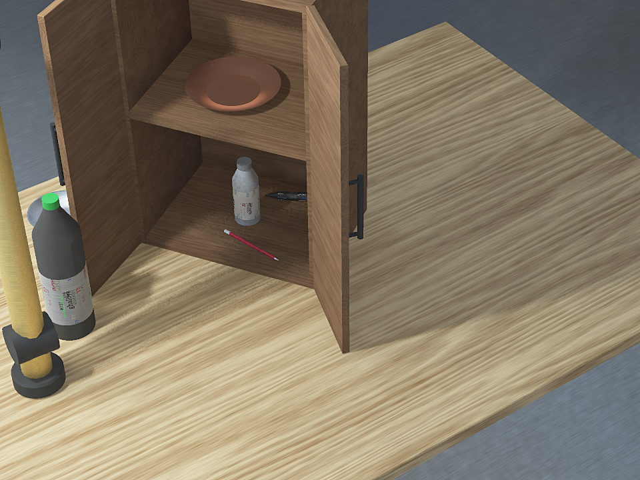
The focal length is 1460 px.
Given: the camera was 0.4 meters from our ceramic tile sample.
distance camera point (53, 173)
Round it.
4.4 meters.
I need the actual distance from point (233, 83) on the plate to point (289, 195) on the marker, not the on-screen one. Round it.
0.3 meters.
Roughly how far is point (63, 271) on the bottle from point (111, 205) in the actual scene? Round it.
0.2 meters.
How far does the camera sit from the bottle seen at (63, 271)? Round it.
2.6 meters.
